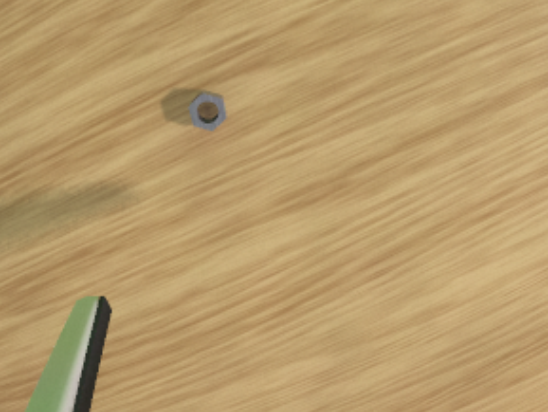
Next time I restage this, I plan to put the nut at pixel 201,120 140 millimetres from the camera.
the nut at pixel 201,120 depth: 162 millimetres
